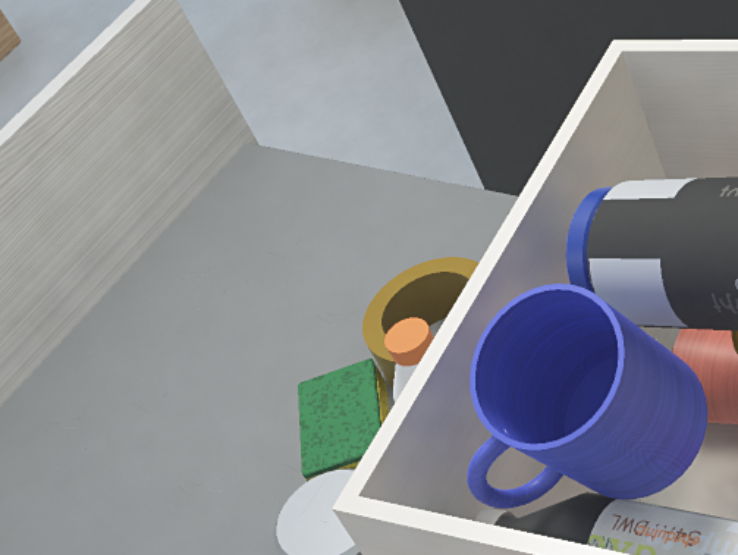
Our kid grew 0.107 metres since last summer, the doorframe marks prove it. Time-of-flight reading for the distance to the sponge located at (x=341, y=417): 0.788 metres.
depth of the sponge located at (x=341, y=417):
0.788 metres
